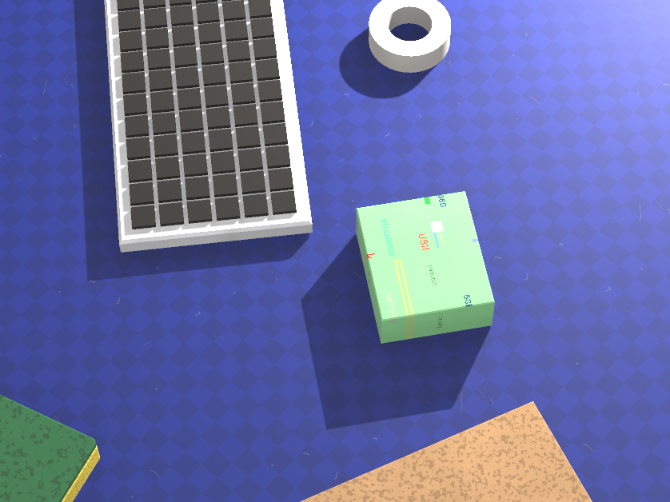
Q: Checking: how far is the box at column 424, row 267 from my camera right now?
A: That's 1154 millimetres.
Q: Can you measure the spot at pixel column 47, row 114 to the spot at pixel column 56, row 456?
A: It comes to 281 millimetres.
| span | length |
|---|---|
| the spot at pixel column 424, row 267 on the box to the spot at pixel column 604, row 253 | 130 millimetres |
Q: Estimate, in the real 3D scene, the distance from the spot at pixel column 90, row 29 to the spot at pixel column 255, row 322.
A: Straight line: 278 millimetres.
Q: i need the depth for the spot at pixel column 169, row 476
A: It's 1109 millimetres away.
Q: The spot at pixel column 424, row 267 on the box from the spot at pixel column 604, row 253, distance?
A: The stated value is 130 millimetres.
